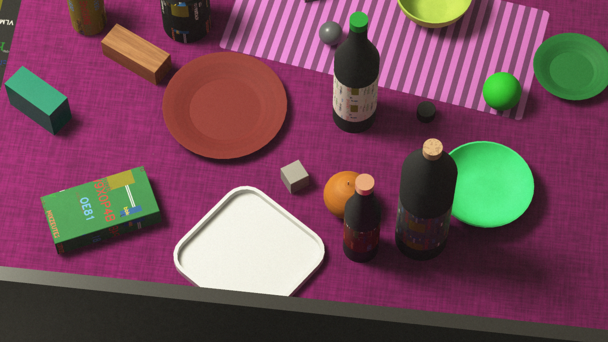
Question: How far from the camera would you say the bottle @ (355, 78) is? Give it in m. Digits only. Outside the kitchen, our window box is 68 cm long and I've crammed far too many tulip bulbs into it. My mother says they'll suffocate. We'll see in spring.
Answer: 2.82

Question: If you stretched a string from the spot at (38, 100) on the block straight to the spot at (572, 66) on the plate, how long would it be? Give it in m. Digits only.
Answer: 0.94

